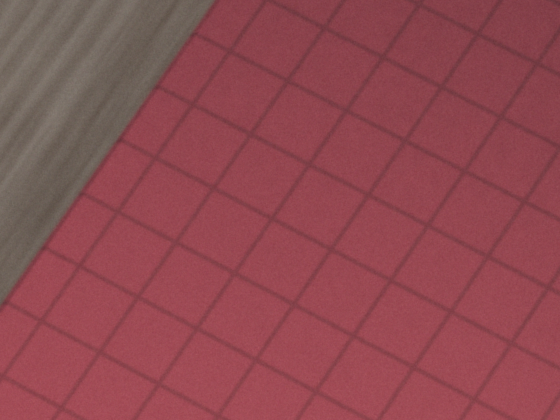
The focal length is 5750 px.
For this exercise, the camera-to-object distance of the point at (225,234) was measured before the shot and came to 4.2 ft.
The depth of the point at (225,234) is 4.2 ft.
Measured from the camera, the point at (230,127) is 4.2 ft away.
